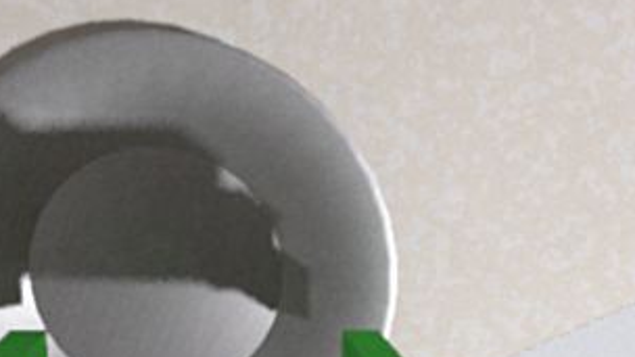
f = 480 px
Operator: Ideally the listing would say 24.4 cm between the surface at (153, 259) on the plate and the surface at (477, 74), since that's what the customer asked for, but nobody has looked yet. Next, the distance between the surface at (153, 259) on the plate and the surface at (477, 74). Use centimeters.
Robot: 14.2 cm
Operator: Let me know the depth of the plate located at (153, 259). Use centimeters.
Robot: 17.7 cm
